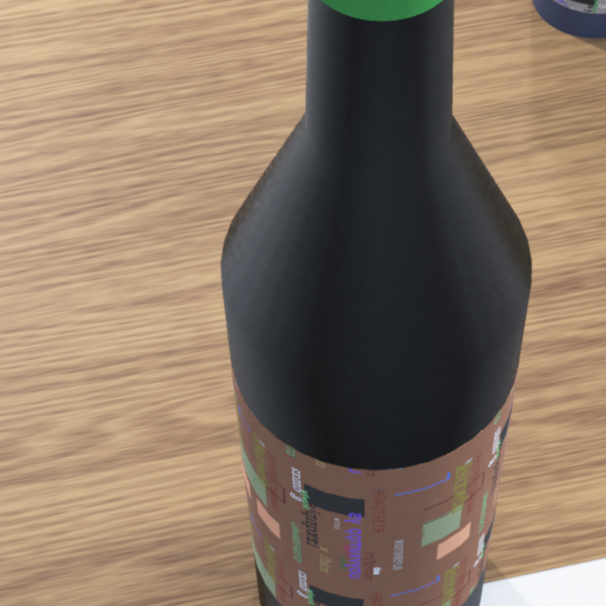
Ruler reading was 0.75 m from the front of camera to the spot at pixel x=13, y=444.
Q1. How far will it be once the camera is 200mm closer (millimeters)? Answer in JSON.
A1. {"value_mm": 550}

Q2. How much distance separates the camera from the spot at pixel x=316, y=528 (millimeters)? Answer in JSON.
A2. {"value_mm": 562}

